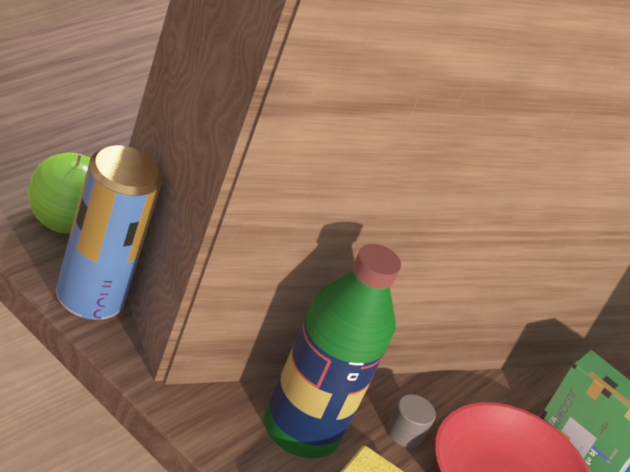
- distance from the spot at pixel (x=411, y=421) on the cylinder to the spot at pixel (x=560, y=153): 22.7 cm
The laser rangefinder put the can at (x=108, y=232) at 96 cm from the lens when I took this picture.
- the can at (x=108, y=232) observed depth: 96 cm
